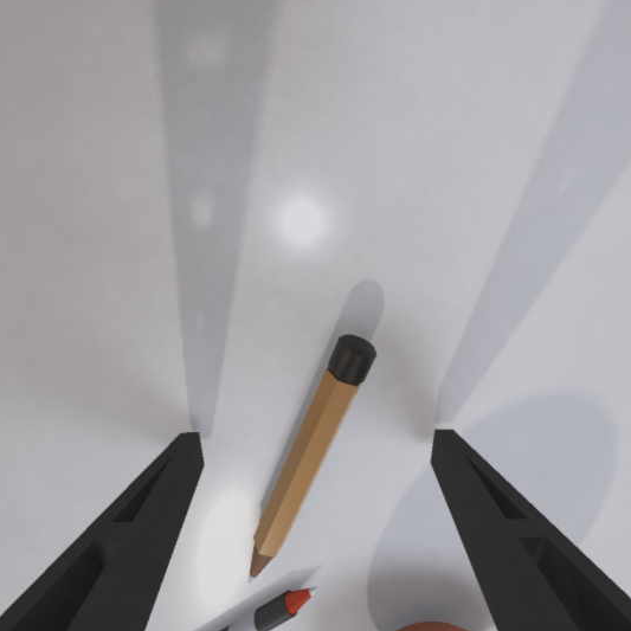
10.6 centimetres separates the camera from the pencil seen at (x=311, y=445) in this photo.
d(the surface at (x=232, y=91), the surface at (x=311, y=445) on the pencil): 10.4 centimetres
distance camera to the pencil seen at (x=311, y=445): 10.6 centimetres
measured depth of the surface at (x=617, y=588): 6.4 centimetres
